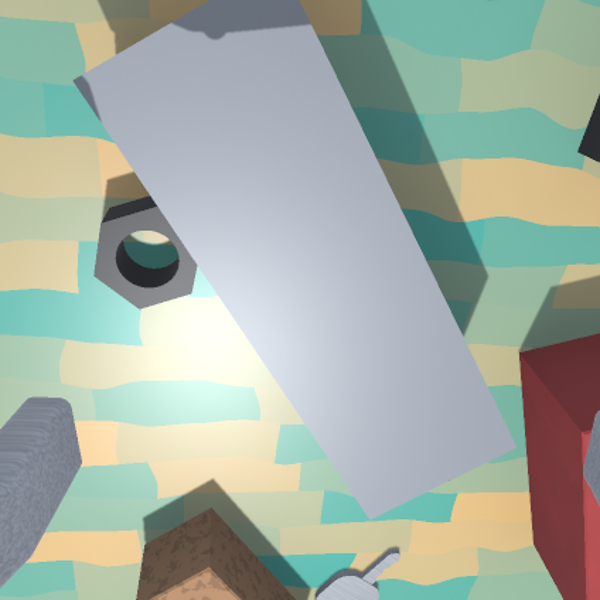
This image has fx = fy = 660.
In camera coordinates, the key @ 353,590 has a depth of 31.3 centimetres.
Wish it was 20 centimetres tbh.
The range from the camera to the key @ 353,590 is 31.3 centimetres.
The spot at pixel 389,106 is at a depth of 22.1 centimetres.
